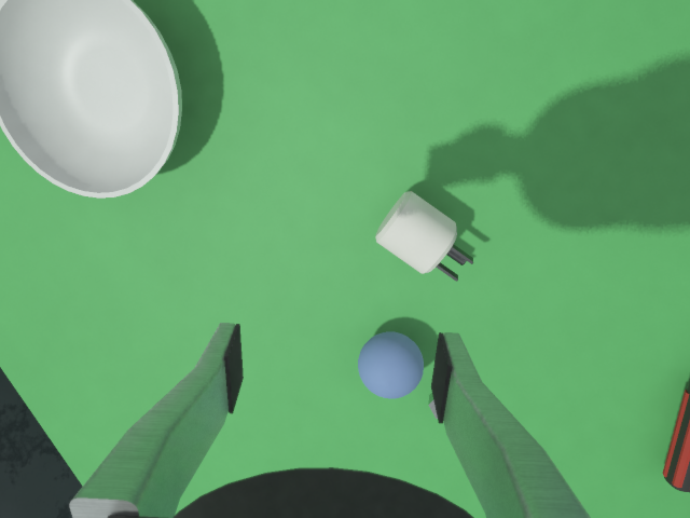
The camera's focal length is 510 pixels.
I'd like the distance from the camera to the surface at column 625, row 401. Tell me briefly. Around 0.311 metres.
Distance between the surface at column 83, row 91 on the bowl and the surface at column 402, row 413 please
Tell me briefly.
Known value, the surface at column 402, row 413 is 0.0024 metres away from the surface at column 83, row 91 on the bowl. That 0.0024 metres doesn't fit this picture. I'd estimate 0.287 metres.
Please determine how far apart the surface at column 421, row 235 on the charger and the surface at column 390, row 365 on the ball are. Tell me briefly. Around 0.08 metres.
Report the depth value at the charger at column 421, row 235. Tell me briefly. Roughly 0.258 metres from the viewpoint.
